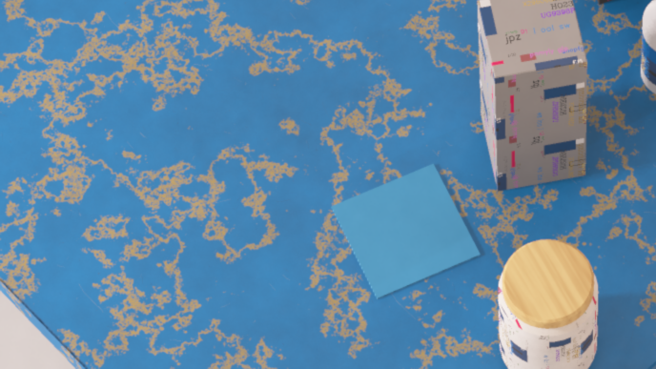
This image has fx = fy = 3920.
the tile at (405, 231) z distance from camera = 10.7 ft
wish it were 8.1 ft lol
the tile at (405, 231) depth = 10.7 ft
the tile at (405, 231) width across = 0.3 ft
